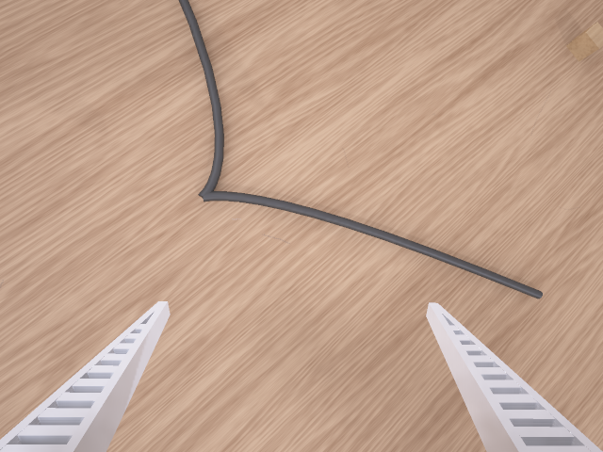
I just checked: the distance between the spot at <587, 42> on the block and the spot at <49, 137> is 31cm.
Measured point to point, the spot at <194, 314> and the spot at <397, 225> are 11cm apart.
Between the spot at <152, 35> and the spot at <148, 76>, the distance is 2cm.
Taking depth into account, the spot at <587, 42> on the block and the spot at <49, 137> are 31cm apart.
